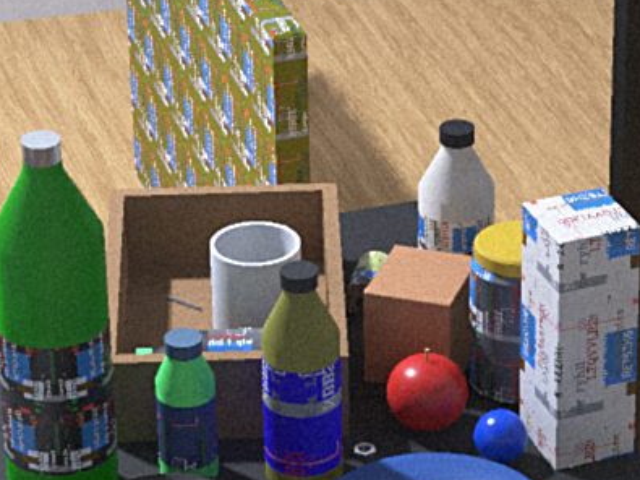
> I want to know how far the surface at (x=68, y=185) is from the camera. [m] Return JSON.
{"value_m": 2.47}
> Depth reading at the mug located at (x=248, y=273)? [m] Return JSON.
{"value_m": 2.74}
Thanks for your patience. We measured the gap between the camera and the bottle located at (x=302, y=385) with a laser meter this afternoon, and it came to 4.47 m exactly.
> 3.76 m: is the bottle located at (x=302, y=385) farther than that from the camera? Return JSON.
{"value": true}
